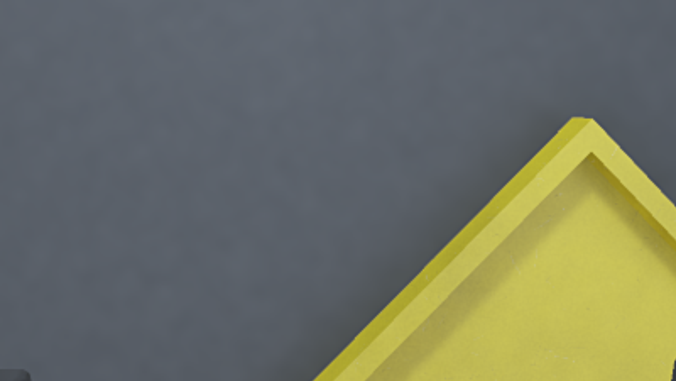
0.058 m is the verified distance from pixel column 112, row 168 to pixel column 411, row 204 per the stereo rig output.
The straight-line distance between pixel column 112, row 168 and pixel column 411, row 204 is 0.058 m.
